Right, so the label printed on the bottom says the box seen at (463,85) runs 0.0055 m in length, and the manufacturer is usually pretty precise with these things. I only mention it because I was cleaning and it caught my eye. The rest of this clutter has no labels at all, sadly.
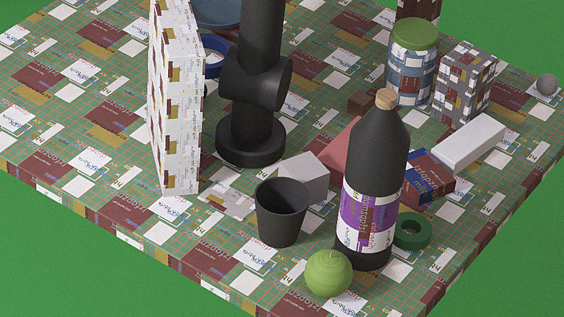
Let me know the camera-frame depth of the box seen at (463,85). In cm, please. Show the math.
0.0055 m can't be right, so I'll go by the picture.
Actual size ≈ 14.8 cm
Edge pixels: (454, 128), (472, 44)
Size in pixels = √((472 − 454)² + (128 − 44)²) = 86 px
Focal length ≈ 1440 px
Depth = focal length × actual size ÷ size in pixels = 1440 × 14.8 ÷ 86 = 247.8 cm
